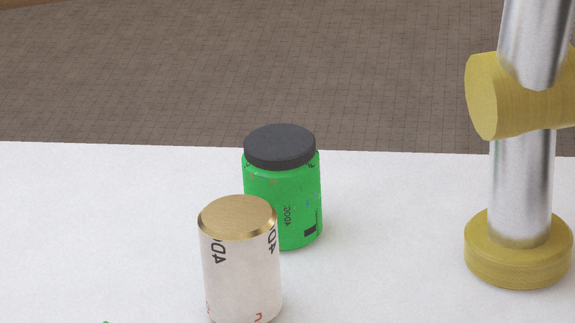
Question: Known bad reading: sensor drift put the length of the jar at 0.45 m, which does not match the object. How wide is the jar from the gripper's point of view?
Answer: about 0.078 m

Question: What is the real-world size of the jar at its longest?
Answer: about 0.13 m

